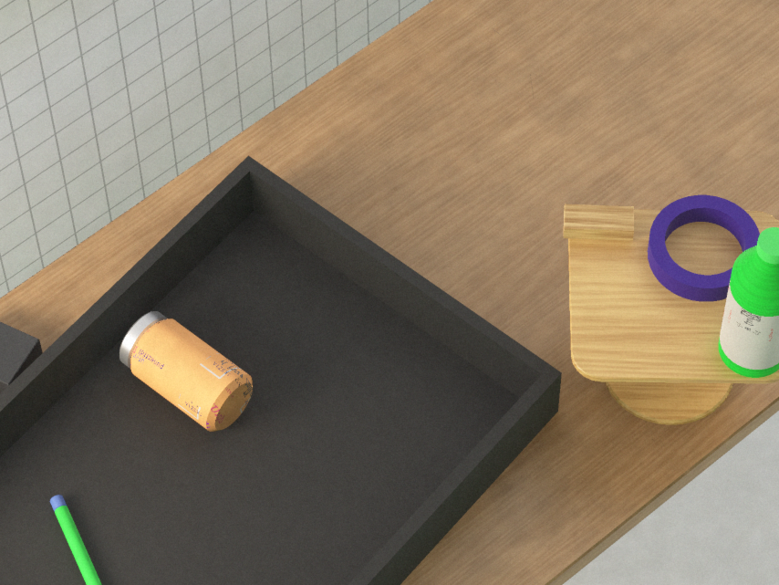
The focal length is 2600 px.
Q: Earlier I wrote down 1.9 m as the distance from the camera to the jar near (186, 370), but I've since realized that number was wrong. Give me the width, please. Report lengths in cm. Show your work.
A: Distance from the camera ≈ 252.3 cm
Edge pixels: (165, 398), (205, 344)
Size in the image = √((205 - 165)² + (398 - 344)²) = 67 px
Actual size = distance from the camera × size in the image / focal length = 252.3 × 67 / 2600 = 6.5 cm
